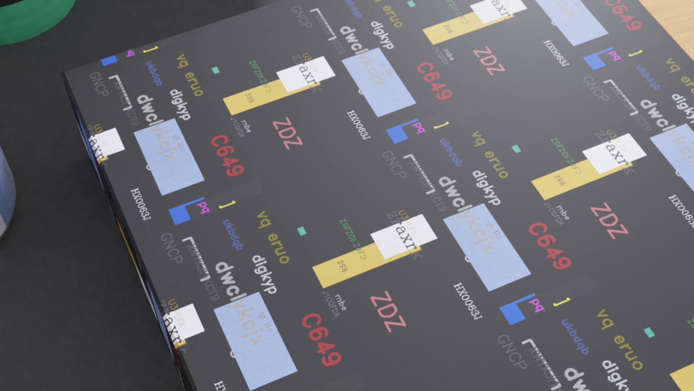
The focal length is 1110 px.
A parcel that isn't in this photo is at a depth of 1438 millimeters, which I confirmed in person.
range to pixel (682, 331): 238 millimeters.
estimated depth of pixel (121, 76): 287 millimeters.
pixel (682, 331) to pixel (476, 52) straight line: 92 millimeters.
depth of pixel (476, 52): 289 millimeters.
